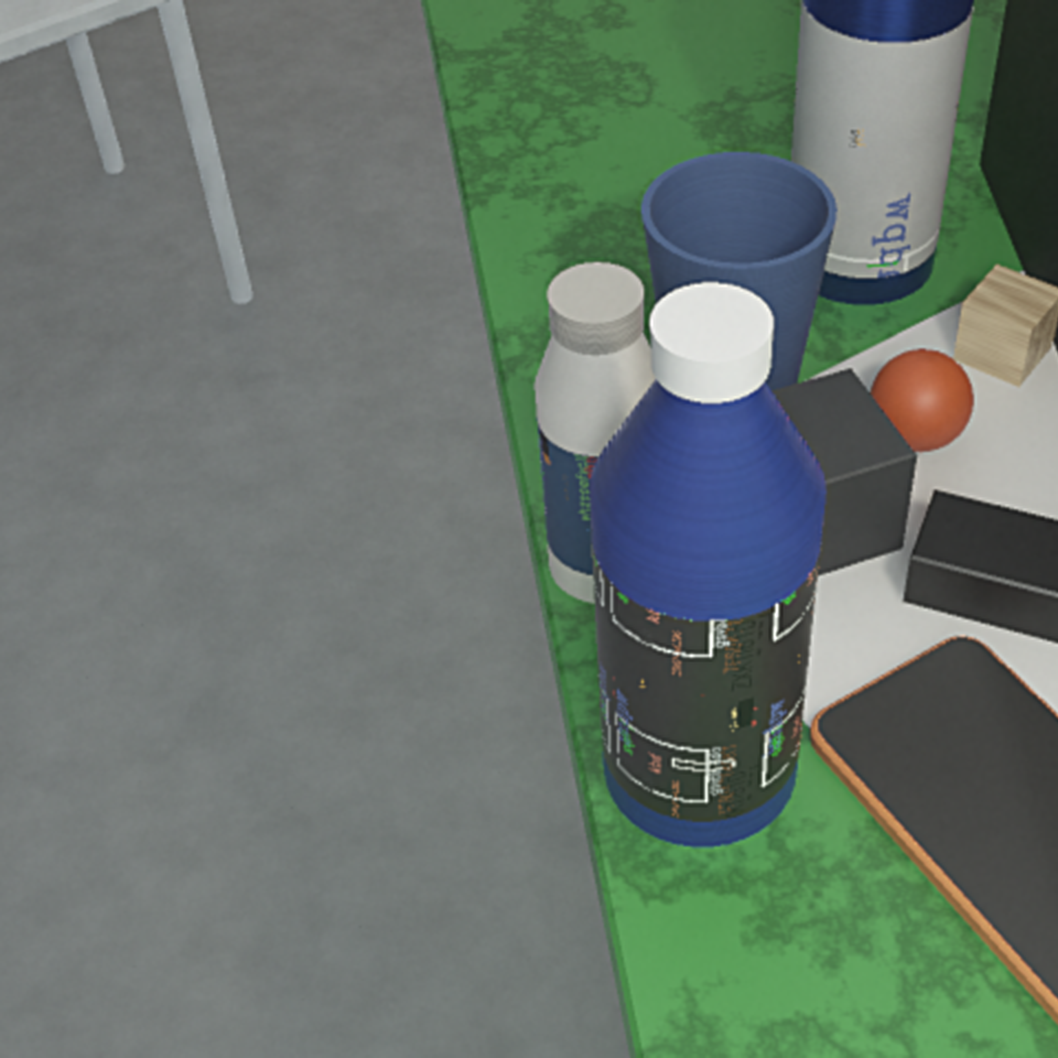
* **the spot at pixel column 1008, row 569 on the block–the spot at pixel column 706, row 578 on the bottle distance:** 17.7 cm.
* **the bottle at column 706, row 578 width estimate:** 6.1 cm.
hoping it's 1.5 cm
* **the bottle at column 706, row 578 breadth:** 6.1 cm.
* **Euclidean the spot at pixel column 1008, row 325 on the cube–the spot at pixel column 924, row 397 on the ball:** 6.3 cm.
